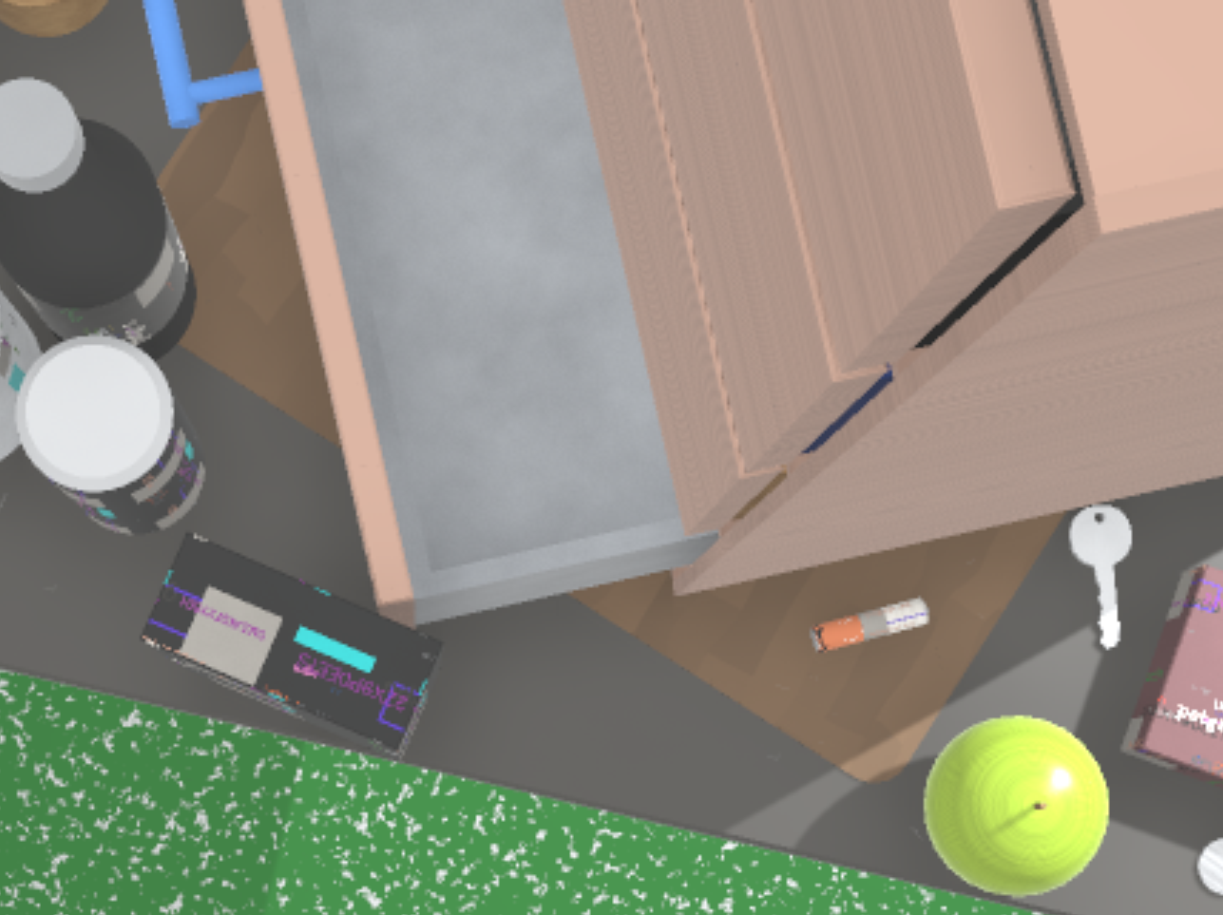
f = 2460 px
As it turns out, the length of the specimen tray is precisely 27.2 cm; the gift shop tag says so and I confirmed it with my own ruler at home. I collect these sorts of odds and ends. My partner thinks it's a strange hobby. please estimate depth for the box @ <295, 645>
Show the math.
True size ~ 9.1 cm
Edges: (164, 590), (422, 702)
Apparent size = sqrt((422 - 164)**2 + (702 - 590)**2) = 281 px
Depth = focal length * true size / apparent size = 2460 * 9.1 / 281 = 79.7 cm
